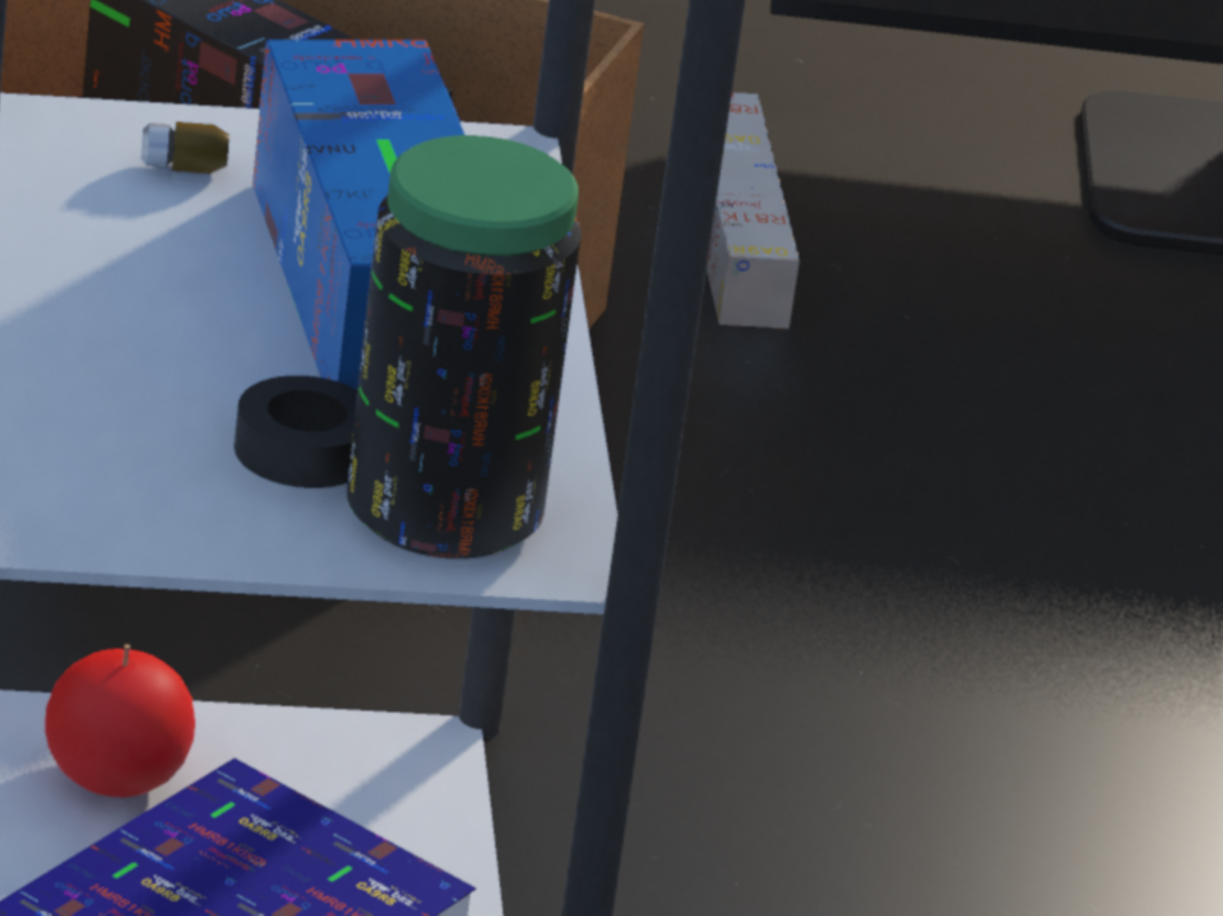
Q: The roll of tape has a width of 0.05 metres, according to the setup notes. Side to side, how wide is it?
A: 0.05 metres
